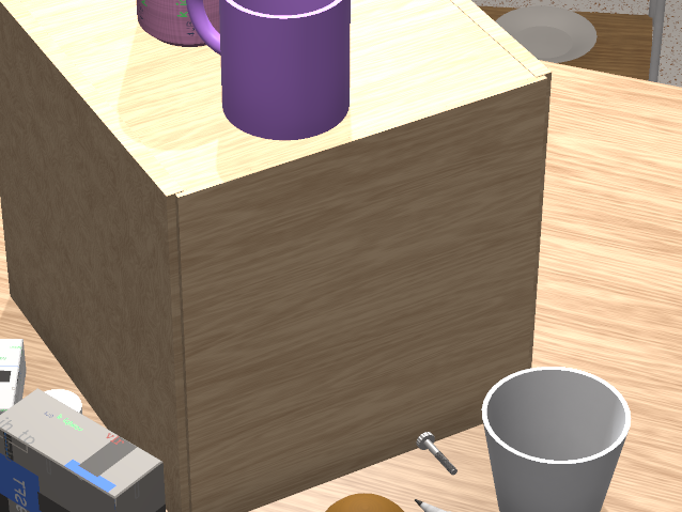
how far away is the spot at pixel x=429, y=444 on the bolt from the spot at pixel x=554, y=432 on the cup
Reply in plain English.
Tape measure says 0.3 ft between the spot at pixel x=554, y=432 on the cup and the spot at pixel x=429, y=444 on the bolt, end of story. 0.3 ft
